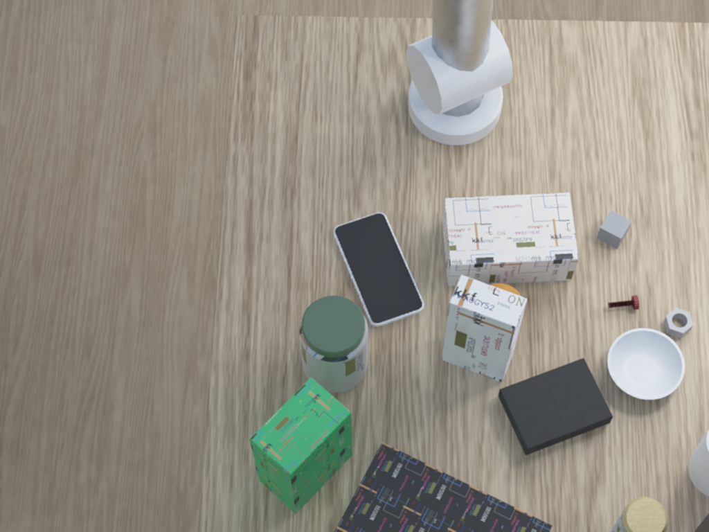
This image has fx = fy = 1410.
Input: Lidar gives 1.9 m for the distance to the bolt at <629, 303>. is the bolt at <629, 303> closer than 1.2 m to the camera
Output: No
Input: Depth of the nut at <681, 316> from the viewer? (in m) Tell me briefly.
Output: 1.9 m from the camera.
